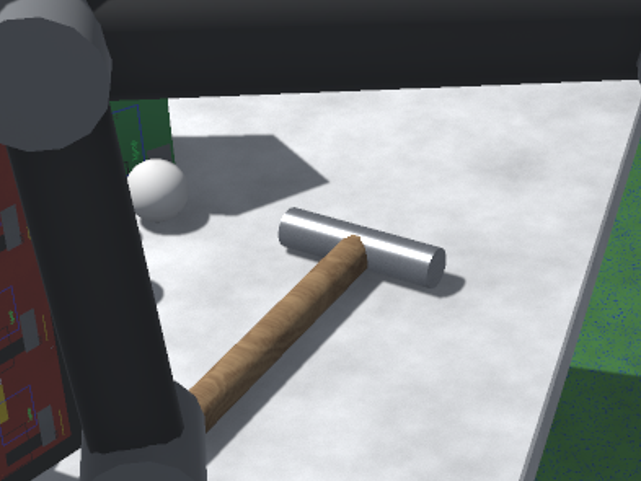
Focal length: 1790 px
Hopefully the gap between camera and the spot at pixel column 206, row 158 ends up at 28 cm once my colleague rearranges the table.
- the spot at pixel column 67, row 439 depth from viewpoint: 84.8 cm
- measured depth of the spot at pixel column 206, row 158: 128.9 cm
